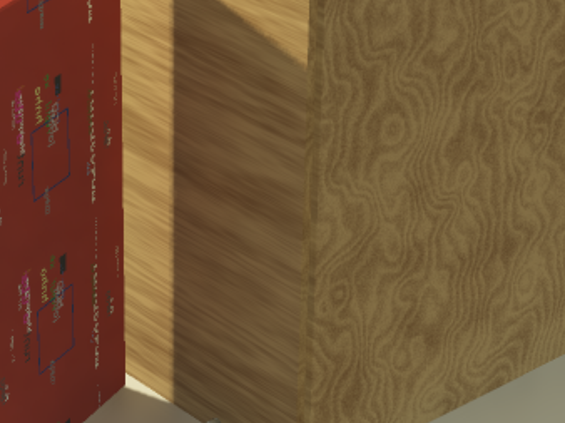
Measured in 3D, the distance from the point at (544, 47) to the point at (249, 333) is 14.1 centimetres.
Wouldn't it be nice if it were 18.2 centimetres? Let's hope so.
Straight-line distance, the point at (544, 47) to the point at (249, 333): 14.1 centimetres.
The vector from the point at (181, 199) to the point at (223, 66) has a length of 6.2 centimetres.
